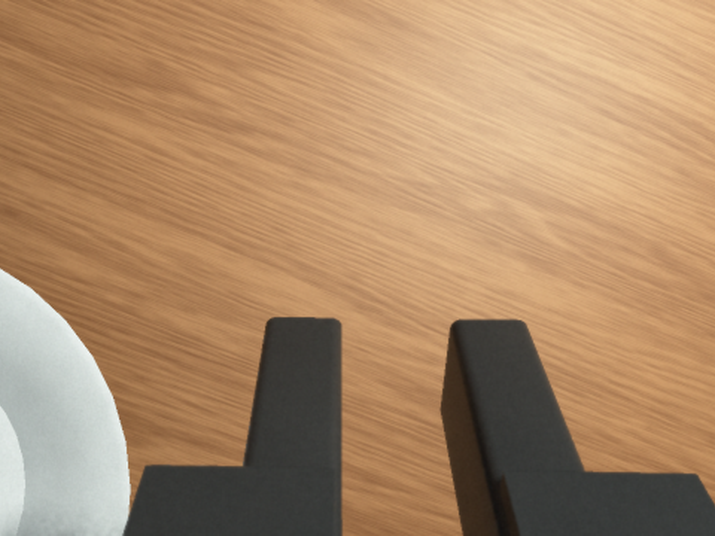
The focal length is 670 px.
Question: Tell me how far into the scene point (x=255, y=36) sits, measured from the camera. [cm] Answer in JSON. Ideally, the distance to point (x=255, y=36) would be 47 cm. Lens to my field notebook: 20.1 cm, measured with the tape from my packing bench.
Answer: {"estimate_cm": 24.1}

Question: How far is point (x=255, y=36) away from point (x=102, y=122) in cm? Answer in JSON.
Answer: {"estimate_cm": 6.3}

